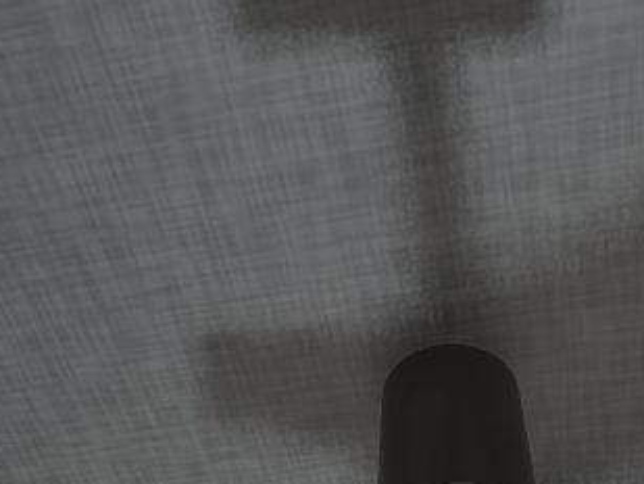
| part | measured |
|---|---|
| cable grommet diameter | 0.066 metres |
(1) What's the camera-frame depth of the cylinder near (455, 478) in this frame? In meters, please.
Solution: 0.183 metres.
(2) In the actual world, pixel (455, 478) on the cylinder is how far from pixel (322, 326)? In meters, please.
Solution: 0.068 metres.
